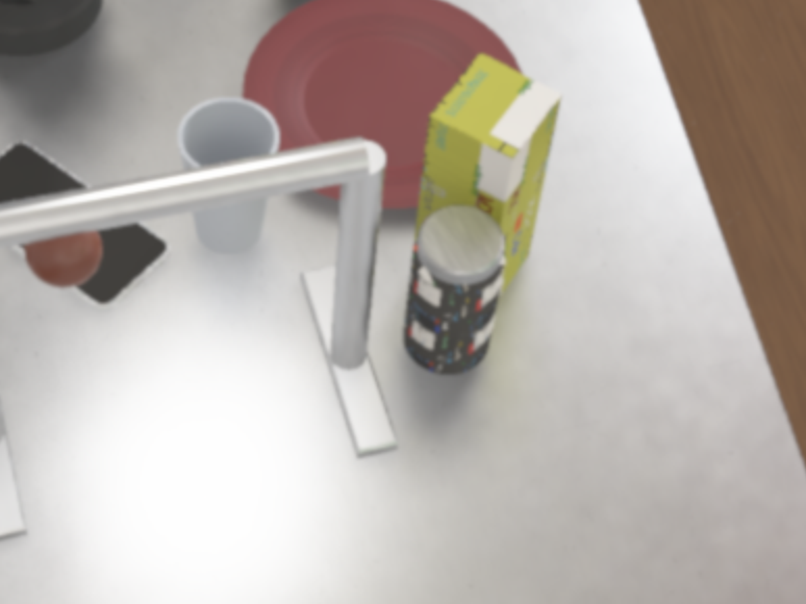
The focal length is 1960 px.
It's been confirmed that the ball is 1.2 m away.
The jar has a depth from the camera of 1.35 m.
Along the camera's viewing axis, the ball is 1.2 m out.
